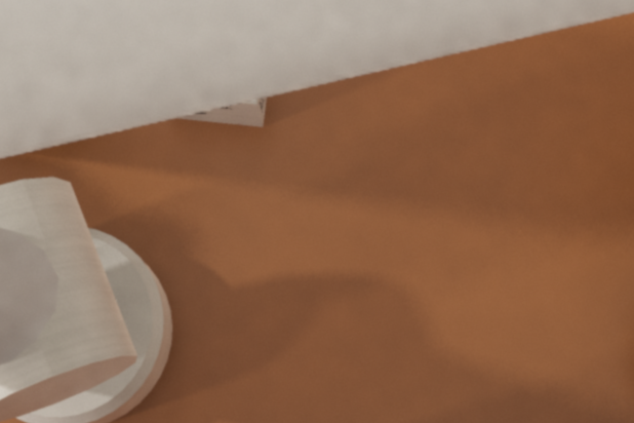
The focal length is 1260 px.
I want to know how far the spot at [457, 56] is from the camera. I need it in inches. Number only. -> 23
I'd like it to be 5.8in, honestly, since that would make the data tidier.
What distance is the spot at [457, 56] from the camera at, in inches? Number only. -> 23
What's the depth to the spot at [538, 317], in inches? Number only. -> 21.9
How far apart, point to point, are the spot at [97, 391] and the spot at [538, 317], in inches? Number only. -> 7.6
